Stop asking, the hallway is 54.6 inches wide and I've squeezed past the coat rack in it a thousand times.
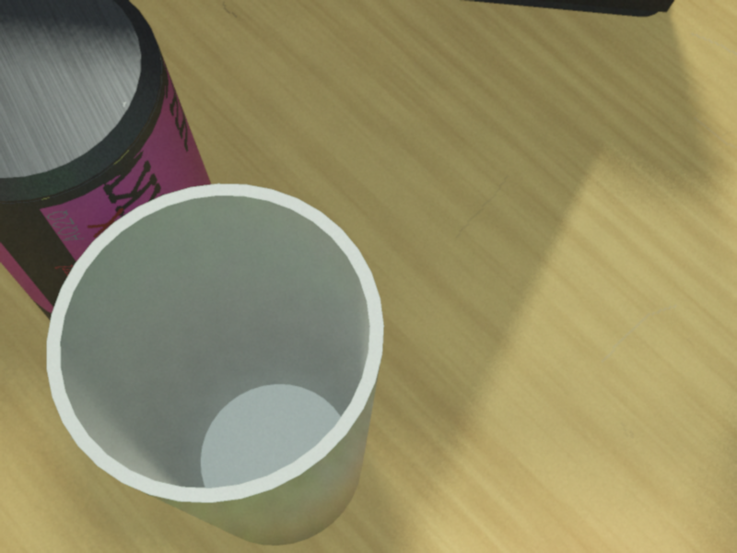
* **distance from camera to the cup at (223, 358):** 13.5 inches
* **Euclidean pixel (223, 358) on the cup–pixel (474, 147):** 4.8 inches
